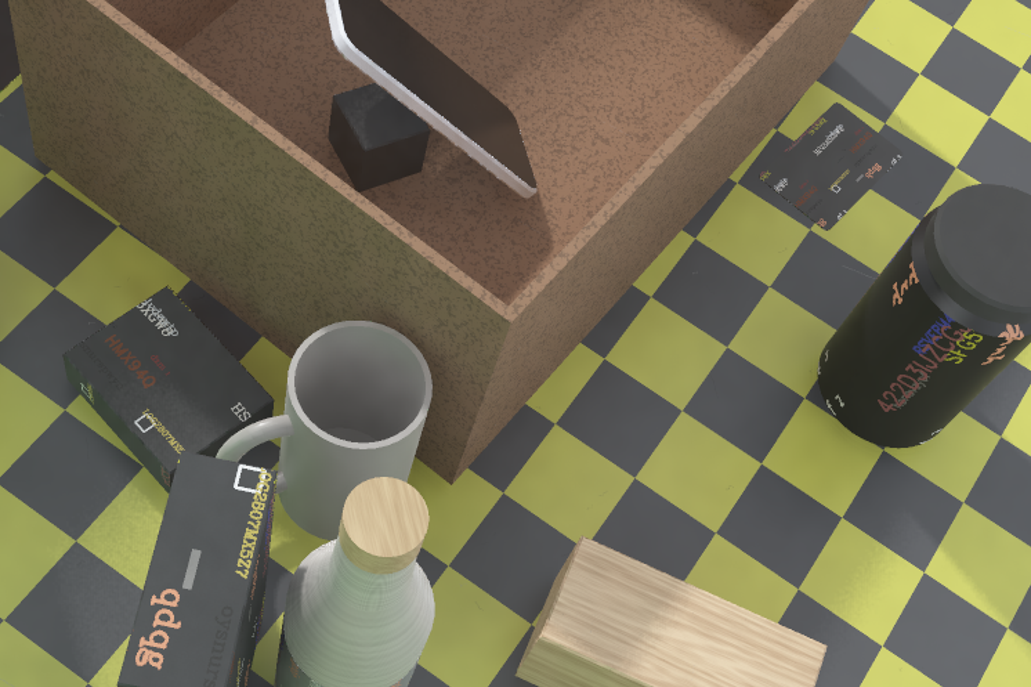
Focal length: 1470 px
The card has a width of 0.052 metres.
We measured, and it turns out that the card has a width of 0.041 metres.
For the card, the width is 0.041 metres.
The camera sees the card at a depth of 0.707 metres.
